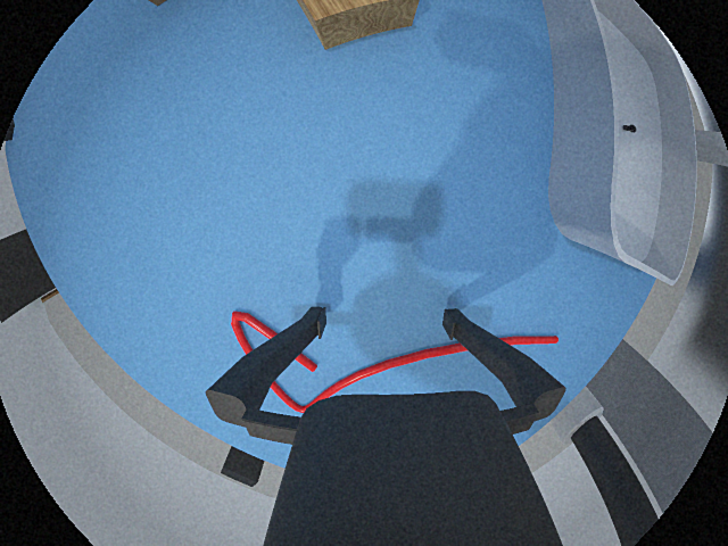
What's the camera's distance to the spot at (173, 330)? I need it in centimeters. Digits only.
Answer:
16.3
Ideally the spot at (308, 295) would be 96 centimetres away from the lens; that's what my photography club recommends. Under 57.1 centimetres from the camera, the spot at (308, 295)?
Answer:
yes
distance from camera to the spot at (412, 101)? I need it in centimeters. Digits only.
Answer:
10.6
